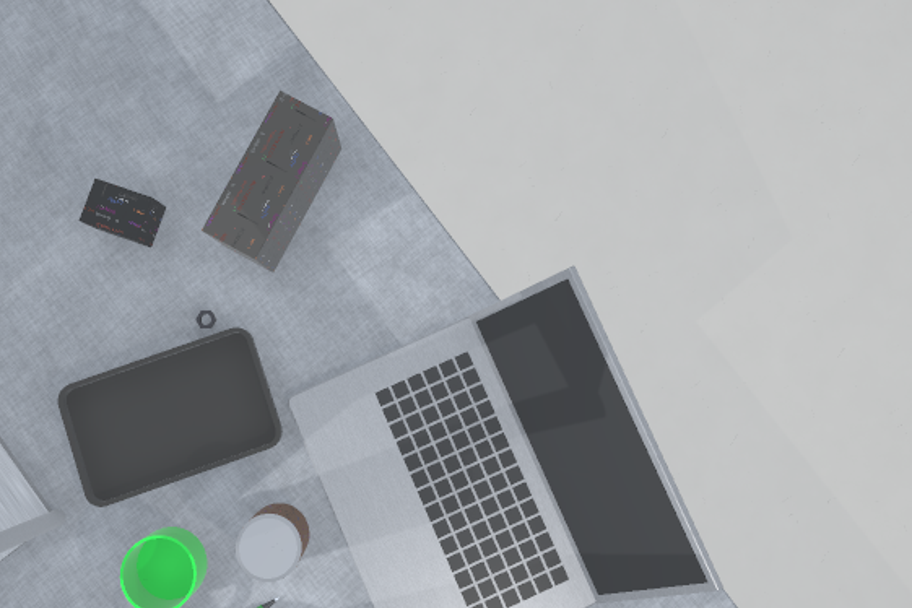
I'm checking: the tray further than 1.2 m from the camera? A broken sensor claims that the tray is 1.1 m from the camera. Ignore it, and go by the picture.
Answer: Yes.
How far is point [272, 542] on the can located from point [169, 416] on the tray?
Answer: Straight line: 0.21 m.
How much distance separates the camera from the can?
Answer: Its depth is about 1.37 m.
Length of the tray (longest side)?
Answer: Around 0.22 m, longest side.
